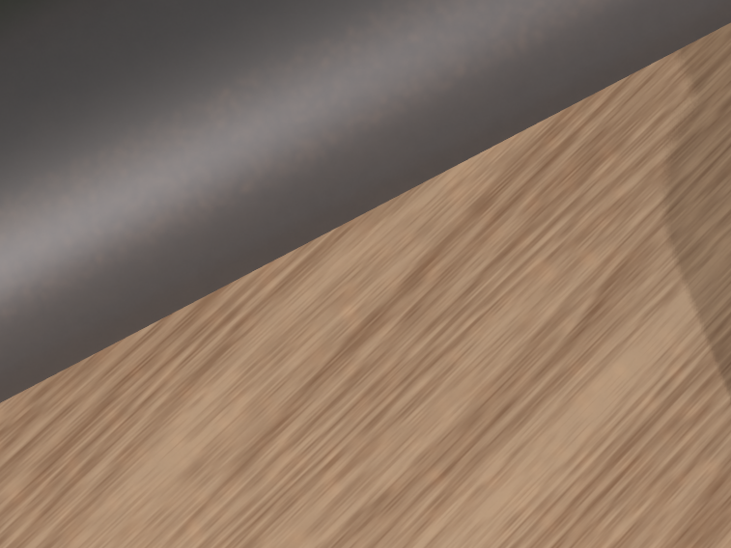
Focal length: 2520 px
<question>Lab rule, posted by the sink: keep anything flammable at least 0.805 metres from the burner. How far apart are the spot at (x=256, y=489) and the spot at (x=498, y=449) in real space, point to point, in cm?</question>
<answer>5.9 cm</answer>
